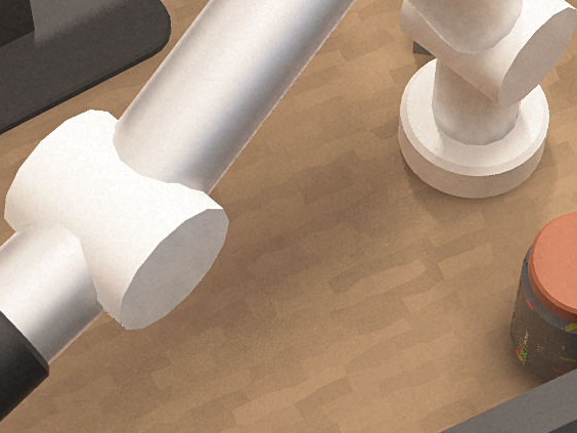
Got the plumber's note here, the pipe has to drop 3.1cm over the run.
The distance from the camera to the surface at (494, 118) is 128.3cm.
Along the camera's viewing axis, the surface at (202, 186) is 98cm out.
